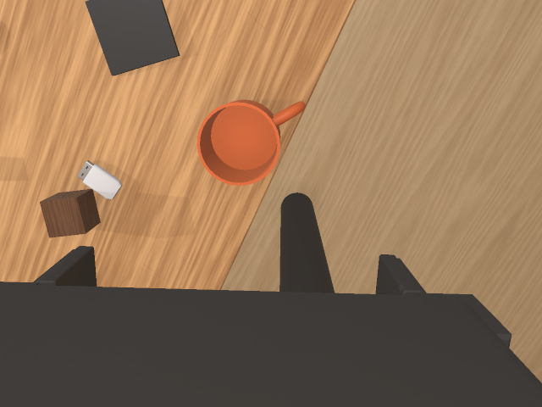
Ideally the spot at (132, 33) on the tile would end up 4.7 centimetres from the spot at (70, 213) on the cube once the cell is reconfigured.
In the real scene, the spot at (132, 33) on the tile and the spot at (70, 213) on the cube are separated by 21.3 centimetres, point to point.
